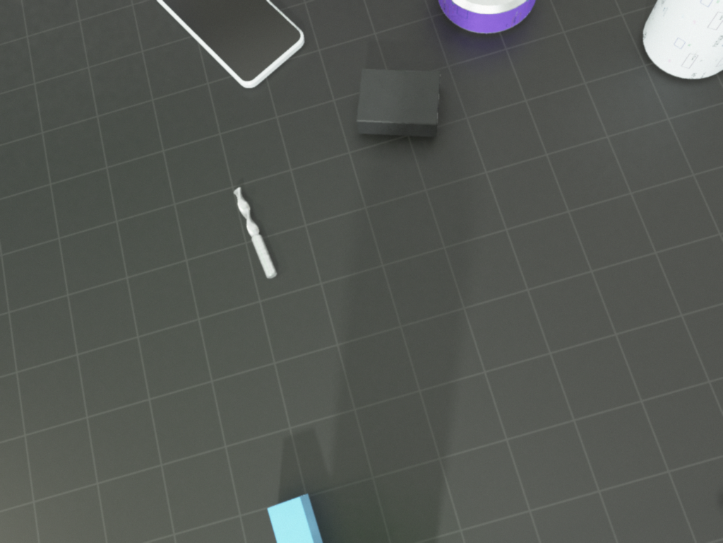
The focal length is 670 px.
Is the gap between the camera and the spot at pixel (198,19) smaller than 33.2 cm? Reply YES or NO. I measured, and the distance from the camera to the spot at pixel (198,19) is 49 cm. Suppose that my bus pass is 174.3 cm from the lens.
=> NO
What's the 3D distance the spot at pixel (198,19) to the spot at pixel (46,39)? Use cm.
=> 12.1 cm
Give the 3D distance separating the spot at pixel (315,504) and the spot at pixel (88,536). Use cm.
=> 14.2 cm
